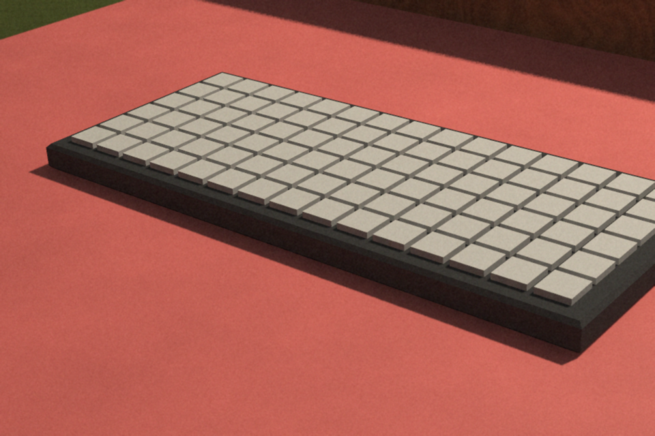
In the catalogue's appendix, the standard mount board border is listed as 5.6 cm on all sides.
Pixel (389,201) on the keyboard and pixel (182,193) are 9.8 cm apart.
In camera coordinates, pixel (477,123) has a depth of 64.4 cm.
